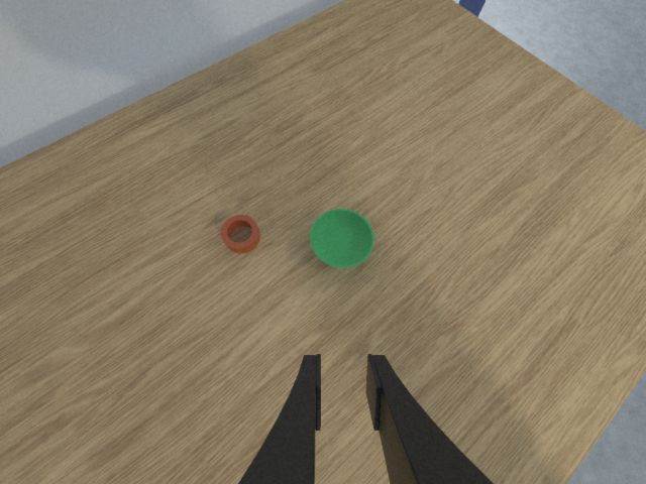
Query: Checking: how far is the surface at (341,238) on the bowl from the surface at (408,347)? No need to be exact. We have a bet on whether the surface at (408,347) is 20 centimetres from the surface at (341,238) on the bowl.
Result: 16 centimetres
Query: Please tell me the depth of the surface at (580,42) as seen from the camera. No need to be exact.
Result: 201 centimetres
